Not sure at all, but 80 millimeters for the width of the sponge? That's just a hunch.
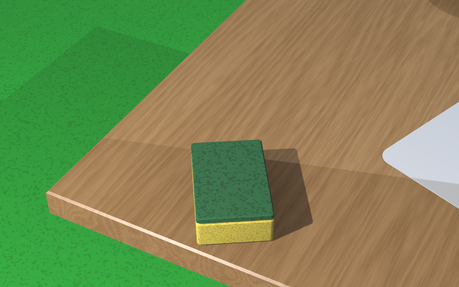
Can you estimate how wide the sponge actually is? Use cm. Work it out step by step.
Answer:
Distance from the camera: about 67.1 cm
Edge pixels: (193, 194), (269, 189)
Span in pixels = sqrt((269 - 193)^2 + (194 - 189)^2) = 76 px
Focal length: about 790 px
Actual span = distance from the camera * span in pixels / focal length = 67.1 * 76 / 790 = 6.5 cm
